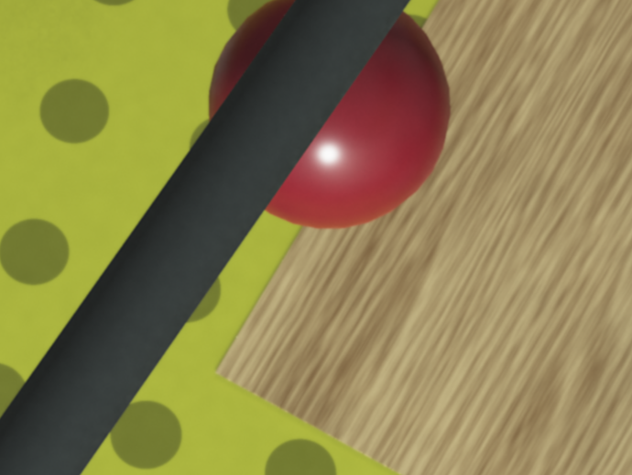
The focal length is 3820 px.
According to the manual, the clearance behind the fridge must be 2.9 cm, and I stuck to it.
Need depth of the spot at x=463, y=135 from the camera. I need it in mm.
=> 1032 mm
